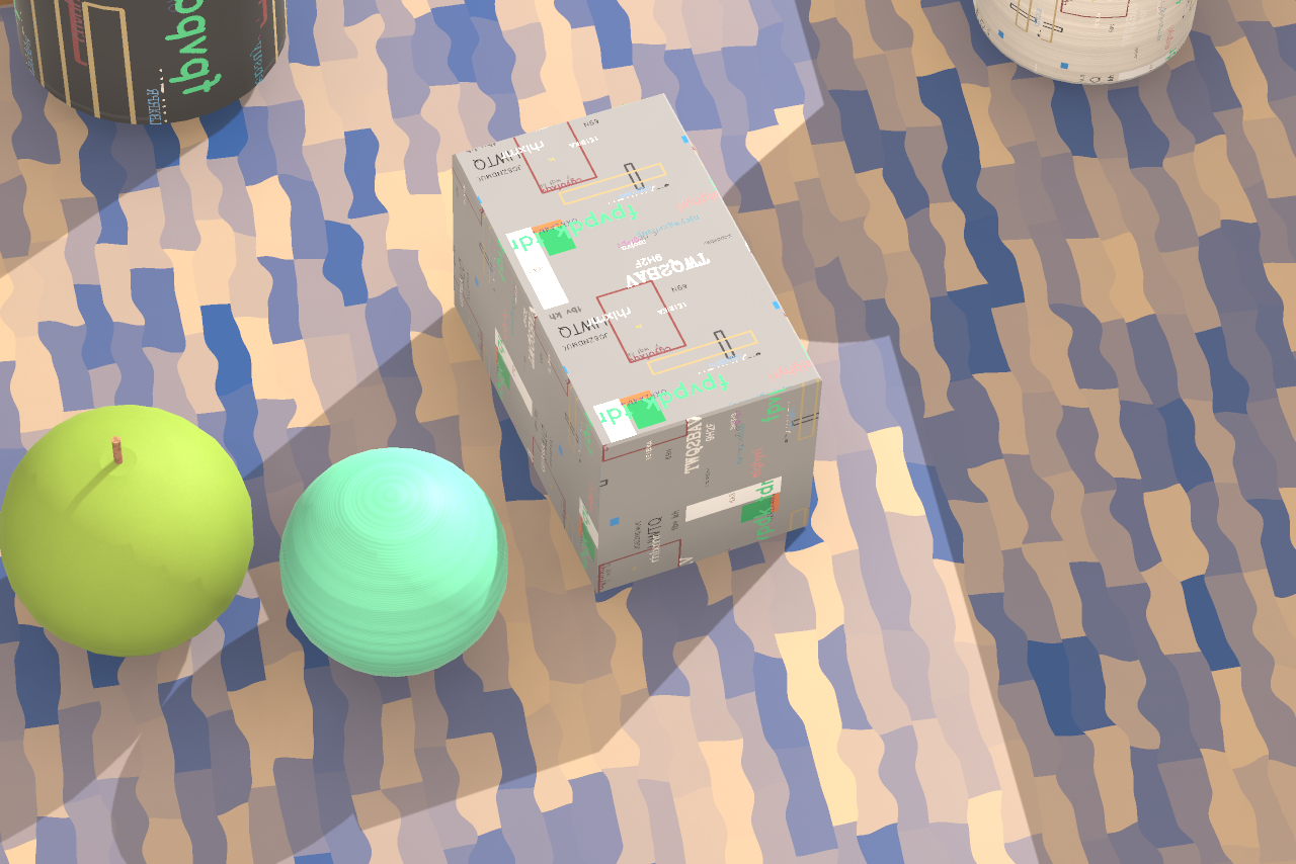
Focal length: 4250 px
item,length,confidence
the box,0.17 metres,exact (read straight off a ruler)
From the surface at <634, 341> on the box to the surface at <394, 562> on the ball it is 0.12 metres.
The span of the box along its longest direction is 0.17 metres.
